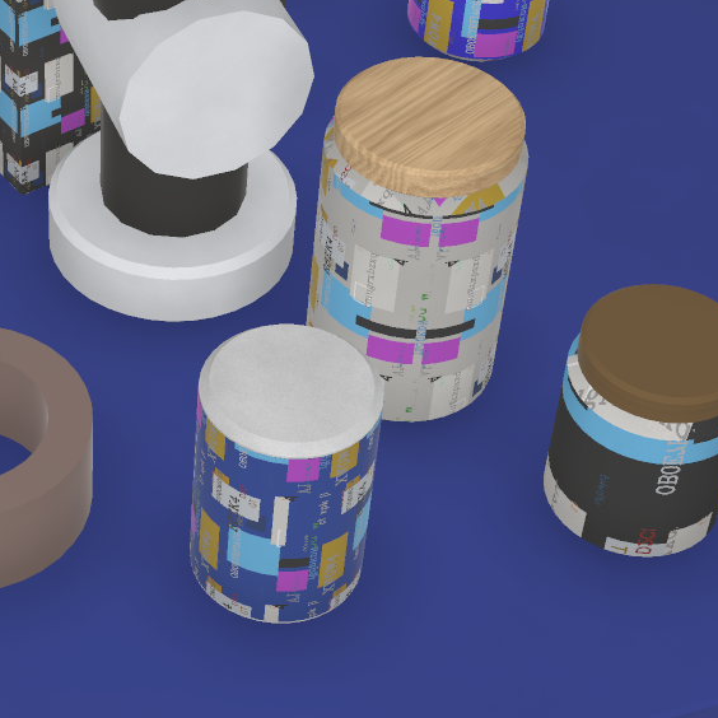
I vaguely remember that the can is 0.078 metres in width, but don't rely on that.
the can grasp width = 0.072 metres.
